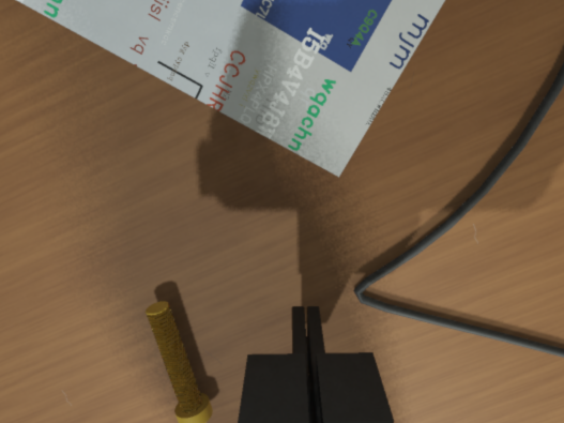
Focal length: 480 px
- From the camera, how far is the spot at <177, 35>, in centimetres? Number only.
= 13.6
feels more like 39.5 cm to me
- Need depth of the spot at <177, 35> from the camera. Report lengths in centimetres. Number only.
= 13.6
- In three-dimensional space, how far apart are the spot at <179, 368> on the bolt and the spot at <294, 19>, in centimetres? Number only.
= 11.6
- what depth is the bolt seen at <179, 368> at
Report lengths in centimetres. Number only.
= 16.2
